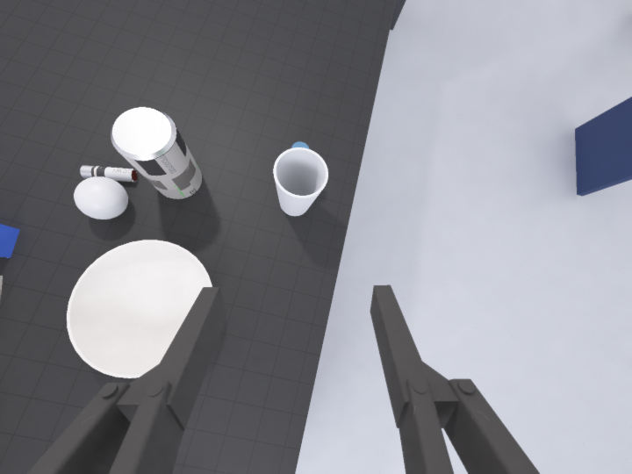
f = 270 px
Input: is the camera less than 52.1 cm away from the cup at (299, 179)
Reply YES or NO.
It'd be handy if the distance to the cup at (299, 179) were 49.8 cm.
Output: YES
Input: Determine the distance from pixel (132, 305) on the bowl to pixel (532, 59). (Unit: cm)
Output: Around 226.2 cm
